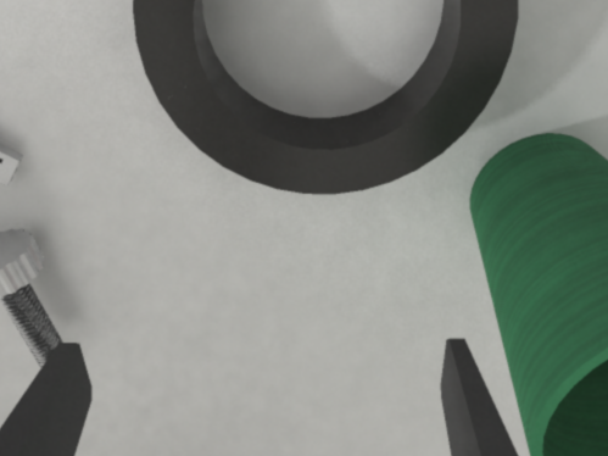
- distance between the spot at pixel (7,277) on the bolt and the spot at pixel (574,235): 18.3 centimetres
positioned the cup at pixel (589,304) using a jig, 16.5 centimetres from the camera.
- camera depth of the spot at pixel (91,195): 25.9 centimetres
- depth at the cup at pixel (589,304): 16.5 centimetres
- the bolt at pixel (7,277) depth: 24.5 centimetres
